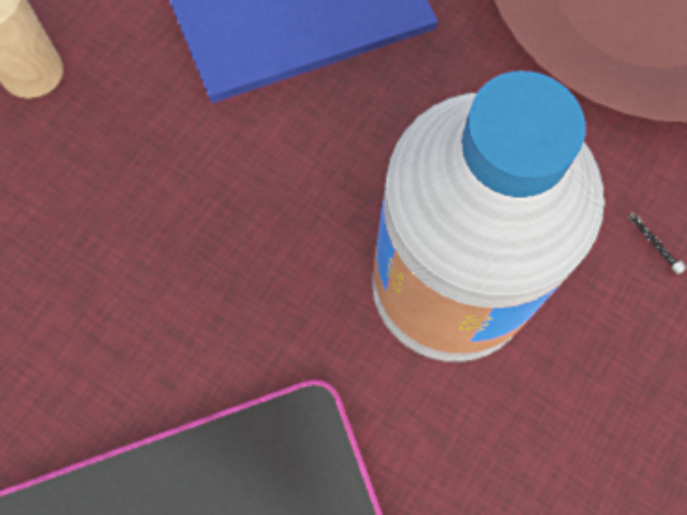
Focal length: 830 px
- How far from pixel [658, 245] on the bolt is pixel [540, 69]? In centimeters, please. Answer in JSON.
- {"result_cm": 9.6}
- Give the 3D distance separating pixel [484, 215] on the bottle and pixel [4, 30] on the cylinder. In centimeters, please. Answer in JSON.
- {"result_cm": 20.3}
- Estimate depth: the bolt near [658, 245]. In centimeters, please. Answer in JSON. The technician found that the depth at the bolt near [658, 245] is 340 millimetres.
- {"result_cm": 34}
